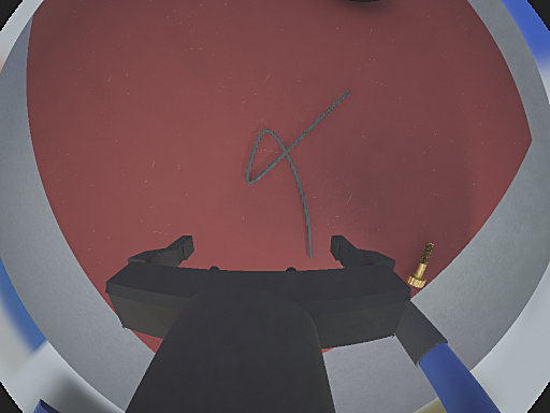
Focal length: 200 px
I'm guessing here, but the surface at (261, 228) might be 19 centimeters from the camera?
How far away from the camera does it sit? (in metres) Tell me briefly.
The surface at (261, 228) sits about 0.216 meters away.
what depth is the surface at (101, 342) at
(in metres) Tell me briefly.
The surface at (101, 342) sits about 1.055 meters away.
